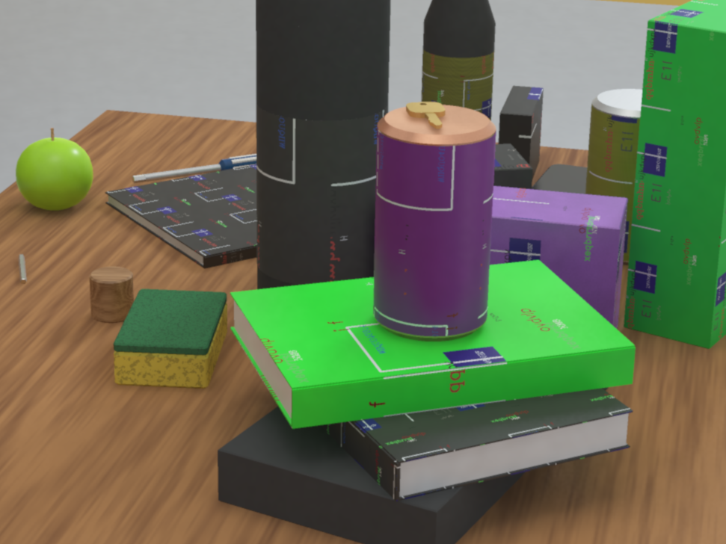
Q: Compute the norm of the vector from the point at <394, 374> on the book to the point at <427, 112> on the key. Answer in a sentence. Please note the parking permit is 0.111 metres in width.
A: The vector from the point at <394, 374> on the book to the point at <427, 112> on the key has a length of 0.147 metres.
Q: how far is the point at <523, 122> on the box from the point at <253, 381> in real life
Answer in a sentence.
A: The Euclidean distance from the point at <523, 122> on the box to the point at <253, 381> measures 0.433 metres.
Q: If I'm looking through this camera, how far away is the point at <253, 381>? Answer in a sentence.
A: Seen from the camera, the point at <253, 381> lies at a depth of 1.11 metres.
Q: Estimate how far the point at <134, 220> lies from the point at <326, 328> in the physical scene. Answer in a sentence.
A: In the real scene, the point at <326, 328> and the point at <134, 220> are separated by 0.425 metres, point to point.
